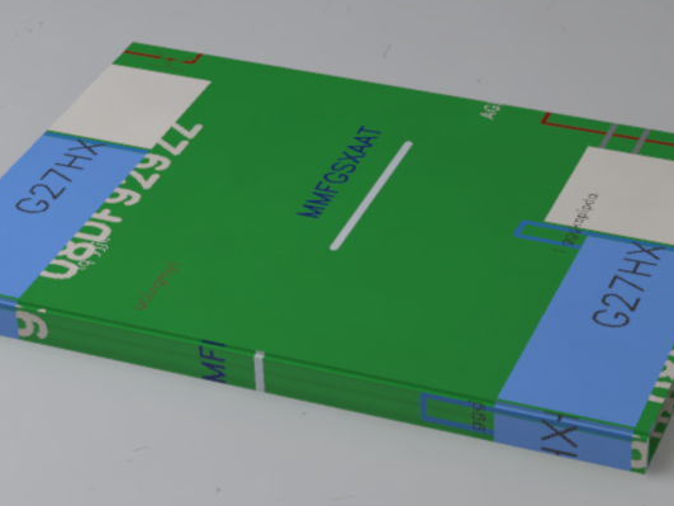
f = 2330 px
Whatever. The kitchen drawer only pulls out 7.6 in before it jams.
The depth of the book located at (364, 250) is 21.3 in.
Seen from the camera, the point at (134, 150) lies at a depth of 23 in.
